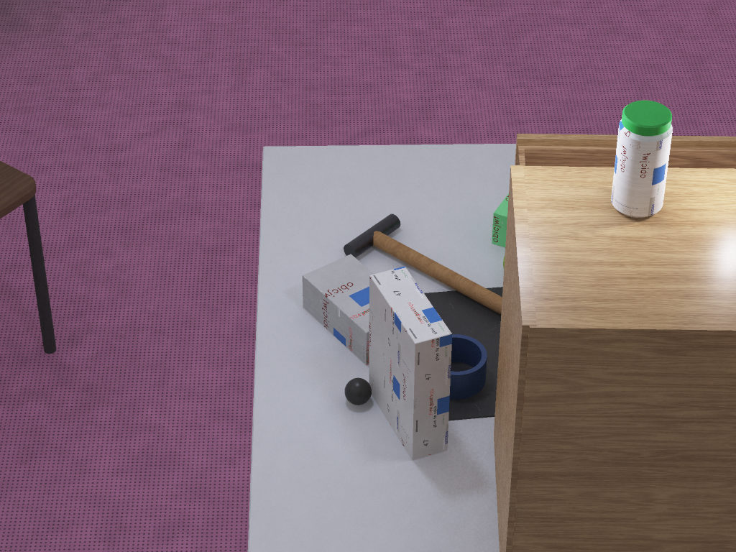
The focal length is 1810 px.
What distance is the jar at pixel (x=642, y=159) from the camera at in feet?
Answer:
7.1
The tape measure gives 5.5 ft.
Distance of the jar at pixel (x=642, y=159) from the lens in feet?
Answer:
5.5
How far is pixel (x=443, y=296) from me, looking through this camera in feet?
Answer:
7.2
